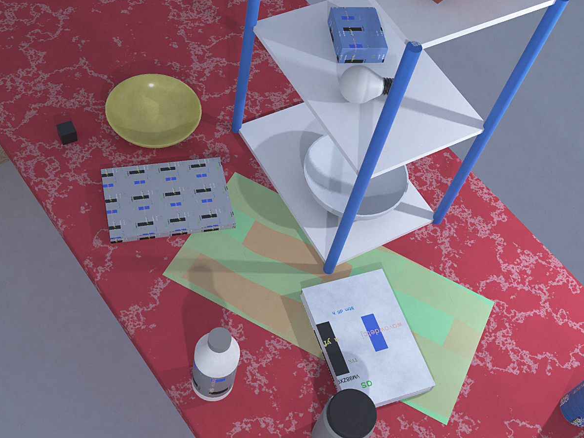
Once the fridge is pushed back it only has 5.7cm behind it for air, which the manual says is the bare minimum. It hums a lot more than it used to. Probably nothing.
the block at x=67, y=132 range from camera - 127.6cm
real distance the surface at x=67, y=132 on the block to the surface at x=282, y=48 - 39.9cm
